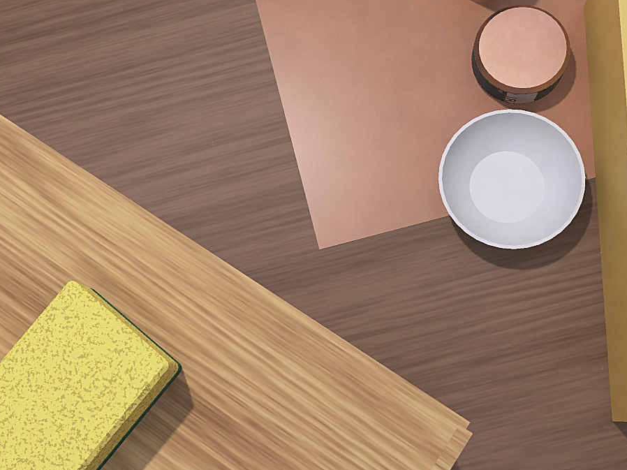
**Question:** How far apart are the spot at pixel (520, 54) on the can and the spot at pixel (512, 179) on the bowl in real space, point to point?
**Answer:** 0.112 m

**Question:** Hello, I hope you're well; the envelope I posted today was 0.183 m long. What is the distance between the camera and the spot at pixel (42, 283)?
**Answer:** 0.436 m

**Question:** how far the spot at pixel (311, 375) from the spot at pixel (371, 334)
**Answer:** 0.405 m

